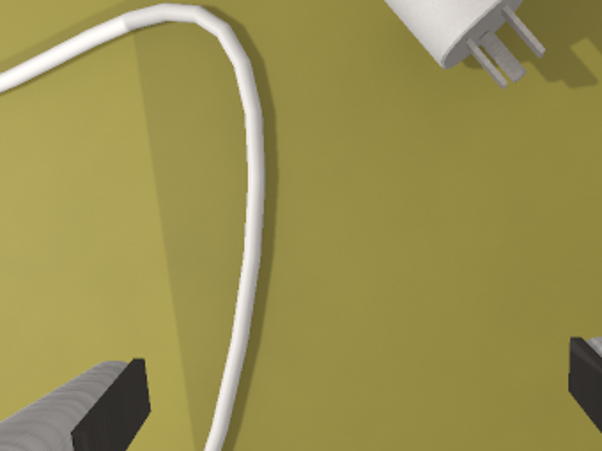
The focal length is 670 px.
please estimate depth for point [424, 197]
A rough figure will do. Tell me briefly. Depth: 21 centimetres.
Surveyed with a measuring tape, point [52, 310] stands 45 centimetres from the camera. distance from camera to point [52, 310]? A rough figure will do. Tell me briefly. According to the information above, 45 centimetres.
